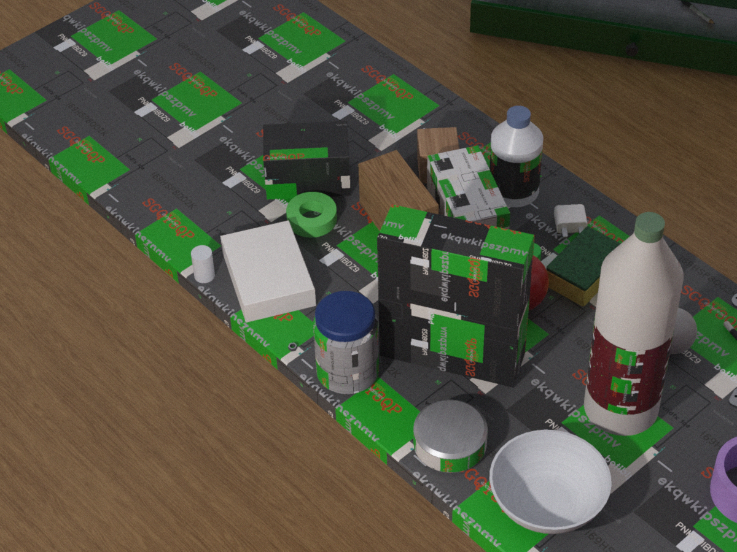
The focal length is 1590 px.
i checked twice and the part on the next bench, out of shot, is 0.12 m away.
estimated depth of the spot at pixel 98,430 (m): 2.87
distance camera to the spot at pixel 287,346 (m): 1.96
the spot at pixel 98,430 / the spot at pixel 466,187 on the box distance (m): 1.11
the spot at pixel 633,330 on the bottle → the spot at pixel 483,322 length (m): 0.19
